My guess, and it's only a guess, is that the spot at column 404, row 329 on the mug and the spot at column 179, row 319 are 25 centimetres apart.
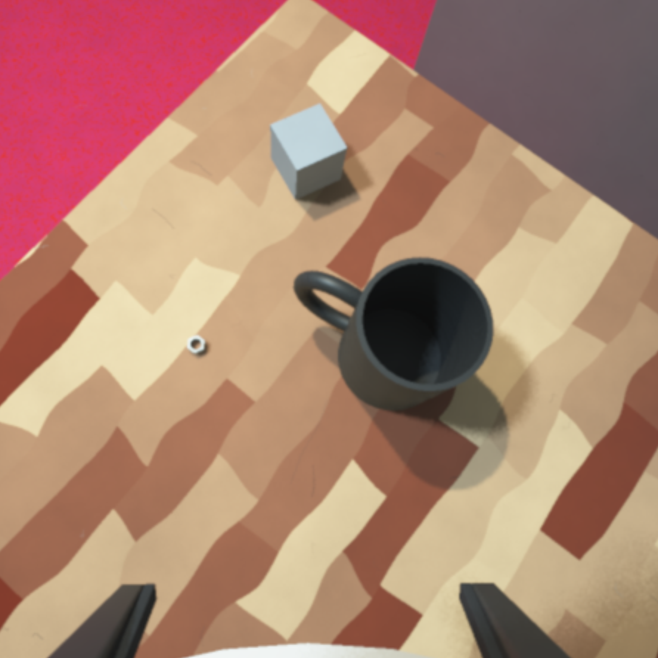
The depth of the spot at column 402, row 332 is 32.6 centimetres.
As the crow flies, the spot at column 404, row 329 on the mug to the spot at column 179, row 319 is 14.1 centimetres.
